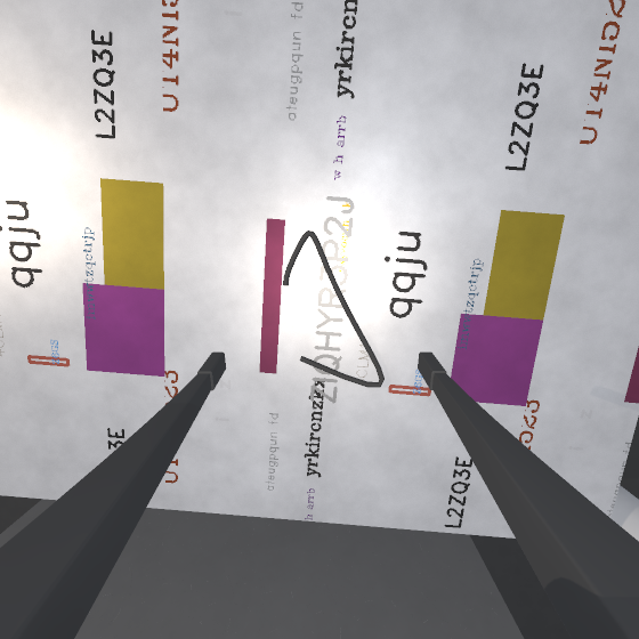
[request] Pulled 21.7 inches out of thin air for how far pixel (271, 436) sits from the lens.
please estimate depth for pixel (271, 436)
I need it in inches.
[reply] Approximately 14.3 inches
